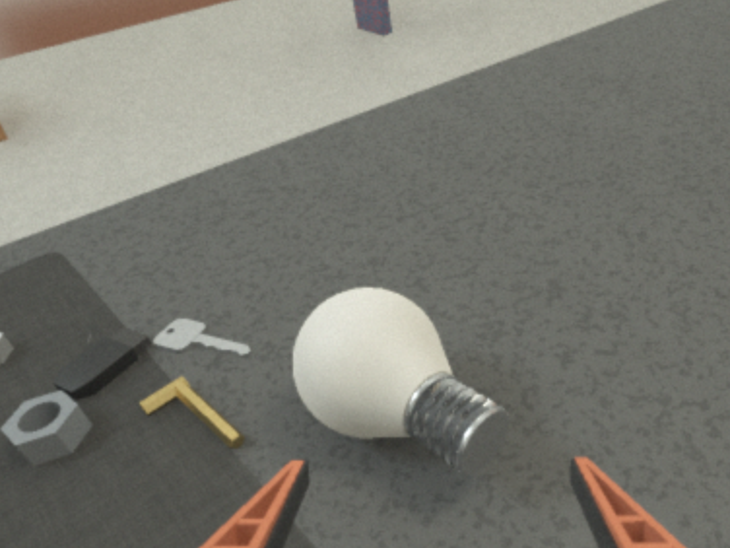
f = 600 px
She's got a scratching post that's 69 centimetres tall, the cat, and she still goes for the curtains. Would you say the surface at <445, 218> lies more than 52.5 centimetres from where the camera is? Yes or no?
No
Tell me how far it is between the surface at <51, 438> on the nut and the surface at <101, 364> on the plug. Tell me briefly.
About 4.6 centimetres, straight-line.
